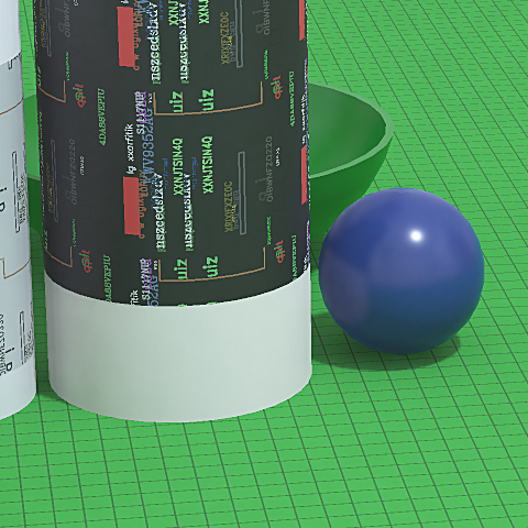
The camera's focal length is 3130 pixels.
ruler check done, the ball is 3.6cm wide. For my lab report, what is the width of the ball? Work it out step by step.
True size ≈ 3.6 cm (given)
There's nothing to calculate: the width is 3.6 cm.
